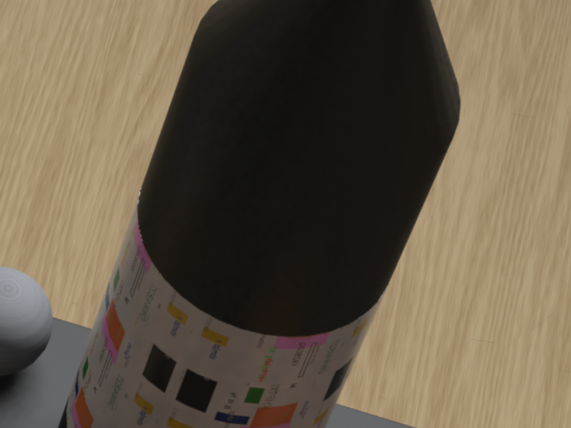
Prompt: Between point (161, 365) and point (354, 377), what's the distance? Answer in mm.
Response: 1095 millimetres.

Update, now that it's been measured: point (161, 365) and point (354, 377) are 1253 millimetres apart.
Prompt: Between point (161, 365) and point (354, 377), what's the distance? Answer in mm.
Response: 1253 millimetres.

